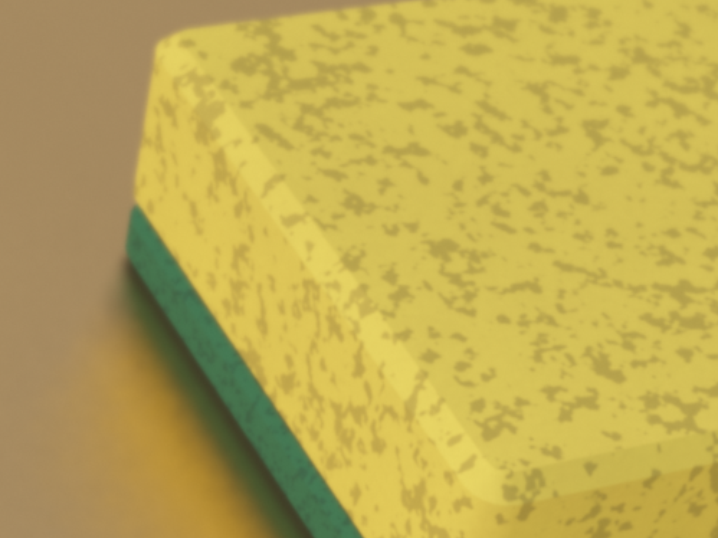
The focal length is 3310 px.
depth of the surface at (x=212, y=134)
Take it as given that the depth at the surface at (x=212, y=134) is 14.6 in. The stated value is 14.6 in.
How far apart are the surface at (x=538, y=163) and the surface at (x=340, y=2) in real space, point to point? It comes to 3.4 in.
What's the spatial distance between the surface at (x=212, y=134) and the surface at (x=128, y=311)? Straight line: 1.2 in.
